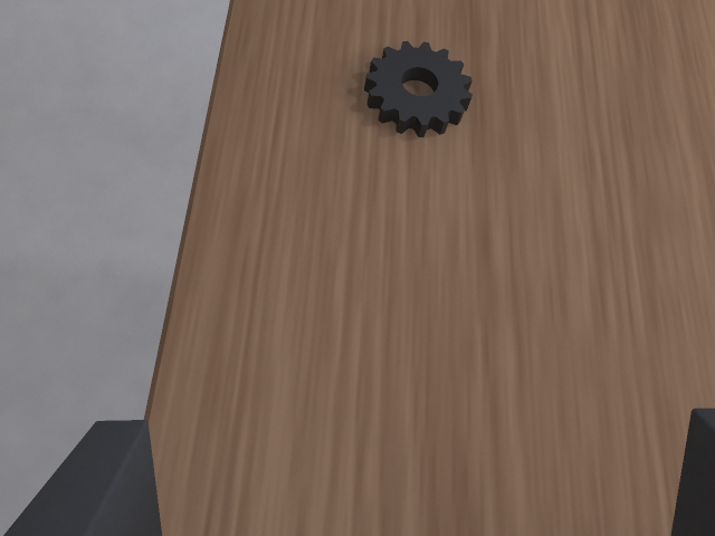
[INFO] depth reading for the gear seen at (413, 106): 24 centimeters
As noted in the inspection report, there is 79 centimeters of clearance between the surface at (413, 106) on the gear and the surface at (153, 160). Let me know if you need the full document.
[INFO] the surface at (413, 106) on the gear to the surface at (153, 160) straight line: 79 centimeters
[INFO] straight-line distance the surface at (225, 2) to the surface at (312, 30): 93 centimeters
